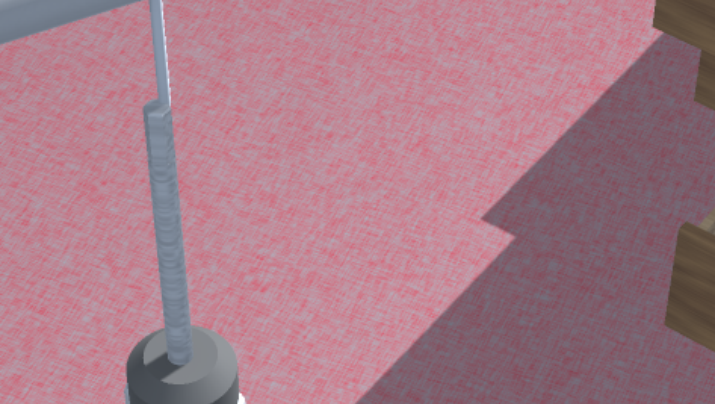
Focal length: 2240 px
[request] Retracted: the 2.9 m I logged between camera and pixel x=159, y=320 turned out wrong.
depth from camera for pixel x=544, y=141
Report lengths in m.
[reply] 2.25 m
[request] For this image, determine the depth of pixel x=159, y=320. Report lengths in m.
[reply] 2.08 m
